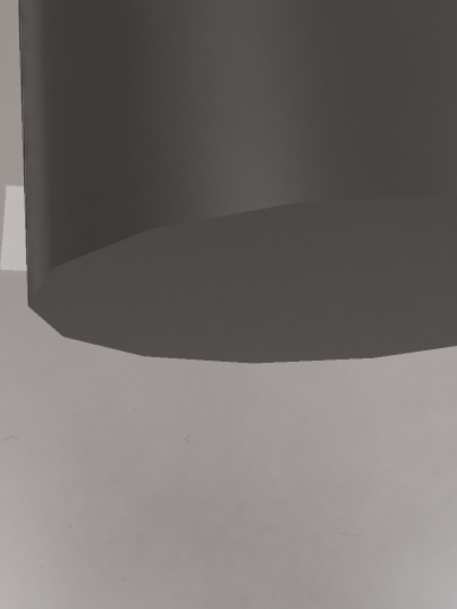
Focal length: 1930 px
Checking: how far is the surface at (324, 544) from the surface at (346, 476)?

31 mm

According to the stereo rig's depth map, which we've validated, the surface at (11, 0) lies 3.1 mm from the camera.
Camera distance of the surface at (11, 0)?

3.1 mm can't be right. It looks like about 903 mm.

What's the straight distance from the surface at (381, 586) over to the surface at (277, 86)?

579 mm

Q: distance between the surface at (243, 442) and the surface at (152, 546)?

60 mm

